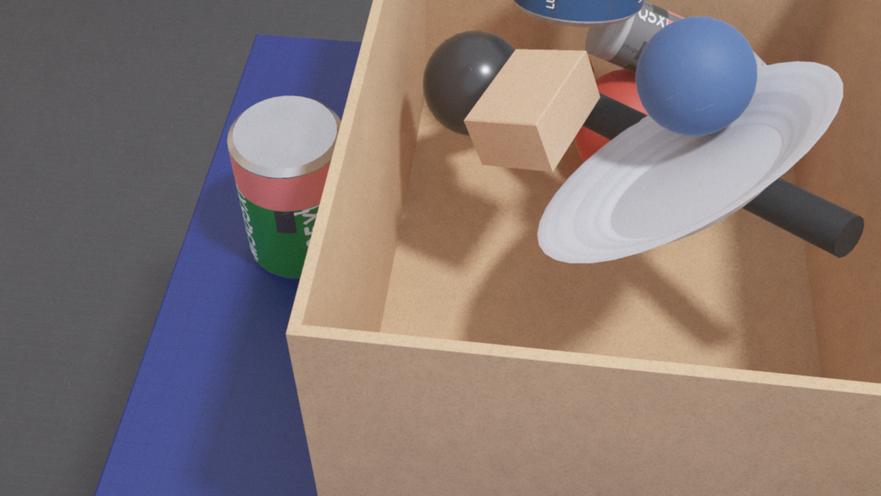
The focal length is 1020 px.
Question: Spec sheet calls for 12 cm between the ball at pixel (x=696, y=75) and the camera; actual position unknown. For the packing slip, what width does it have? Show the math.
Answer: Depth ≈ 56.4 cm
Opposite edges: (635, 76), (757, 76)
Apparent size = 757 - 635 = 122 px
Real size = depth * apparent size / focal length = 56.4 * 122 / 1020 = 6.7 cm
